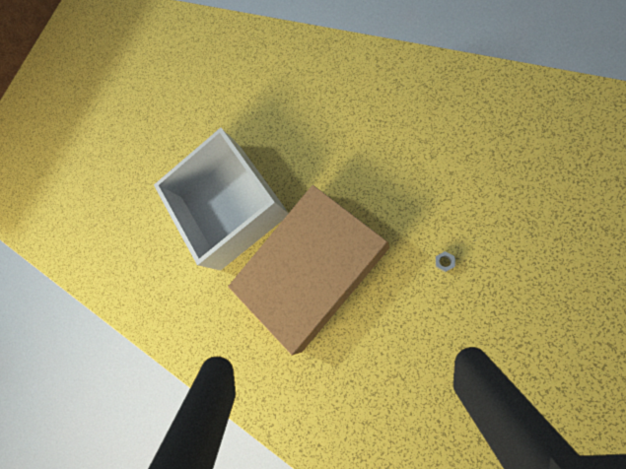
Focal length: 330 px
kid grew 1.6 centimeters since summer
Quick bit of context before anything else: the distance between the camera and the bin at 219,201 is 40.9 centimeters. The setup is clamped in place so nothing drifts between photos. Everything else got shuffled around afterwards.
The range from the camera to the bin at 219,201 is 40.9 centimeters.
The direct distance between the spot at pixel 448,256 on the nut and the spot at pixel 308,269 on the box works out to 13.5 centimeters.
